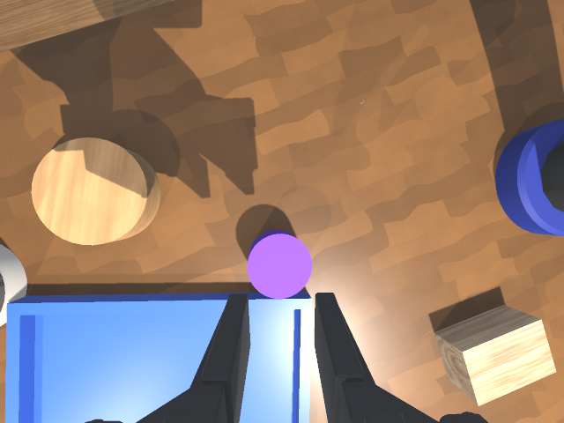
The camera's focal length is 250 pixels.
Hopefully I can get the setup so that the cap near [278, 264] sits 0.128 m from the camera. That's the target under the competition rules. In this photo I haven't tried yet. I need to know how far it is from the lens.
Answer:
0.155 m.
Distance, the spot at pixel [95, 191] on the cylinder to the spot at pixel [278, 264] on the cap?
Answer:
0.119 m.
